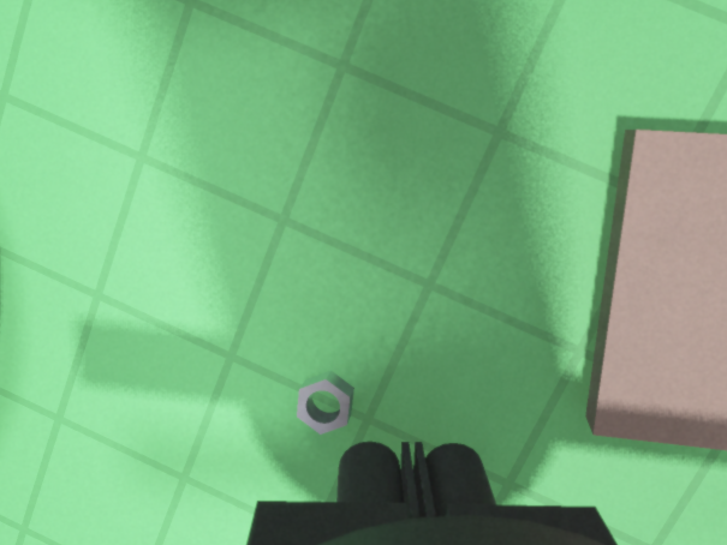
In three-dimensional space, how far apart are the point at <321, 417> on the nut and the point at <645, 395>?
57 mm
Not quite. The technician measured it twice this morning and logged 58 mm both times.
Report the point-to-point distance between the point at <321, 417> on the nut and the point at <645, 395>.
58 mm
